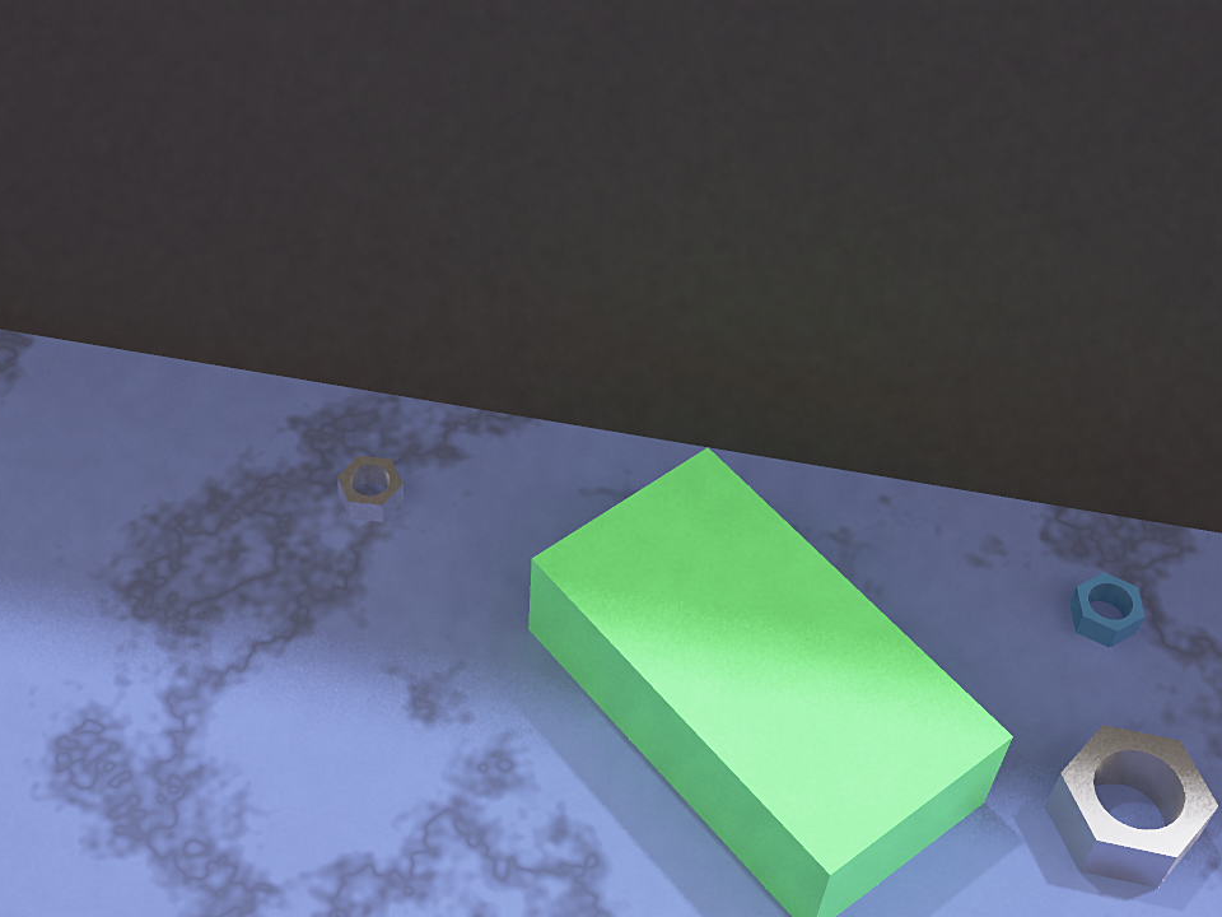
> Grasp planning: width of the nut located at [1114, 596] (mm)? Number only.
11
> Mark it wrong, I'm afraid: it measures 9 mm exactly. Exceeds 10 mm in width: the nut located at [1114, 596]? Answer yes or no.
No.
